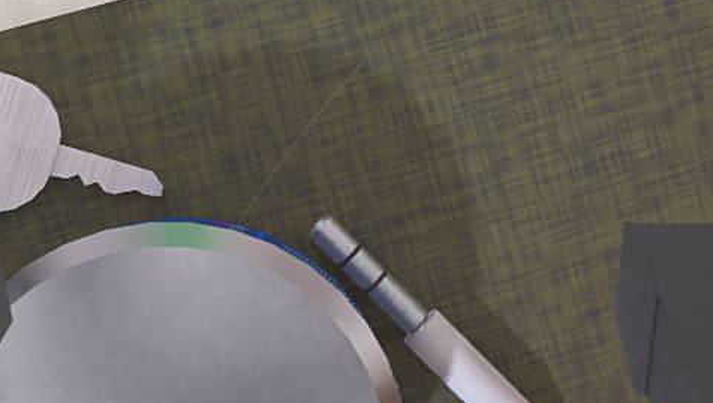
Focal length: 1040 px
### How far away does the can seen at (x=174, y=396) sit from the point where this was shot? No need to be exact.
18 cm

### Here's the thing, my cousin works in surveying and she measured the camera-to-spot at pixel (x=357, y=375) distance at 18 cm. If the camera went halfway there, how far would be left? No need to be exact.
9 cm

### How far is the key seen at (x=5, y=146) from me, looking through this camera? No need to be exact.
21 cm

